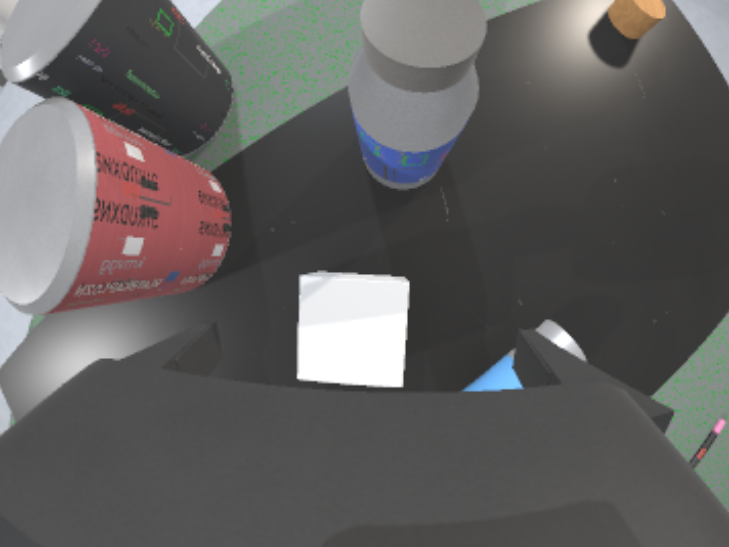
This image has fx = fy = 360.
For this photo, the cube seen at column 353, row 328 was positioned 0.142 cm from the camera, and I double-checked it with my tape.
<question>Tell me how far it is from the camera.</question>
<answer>I think there's been a mix-up: it looks like 0.142 m, not 0.142 cm.</answer>
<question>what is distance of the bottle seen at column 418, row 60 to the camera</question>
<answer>Approx. 0.068 m.</answer>
